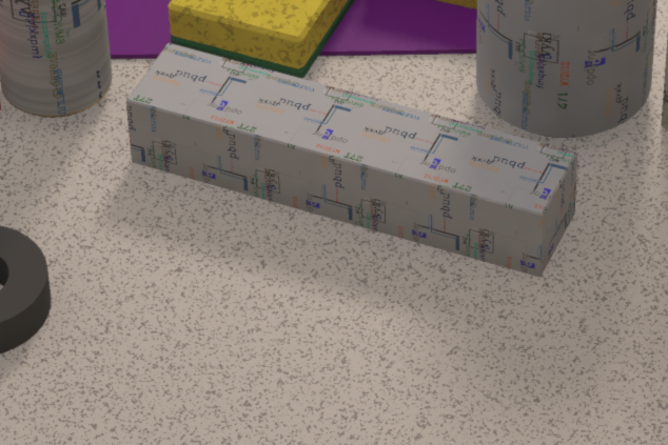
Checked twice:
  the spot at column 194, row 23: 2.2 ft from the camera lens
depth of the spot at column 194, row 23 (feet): 2.2
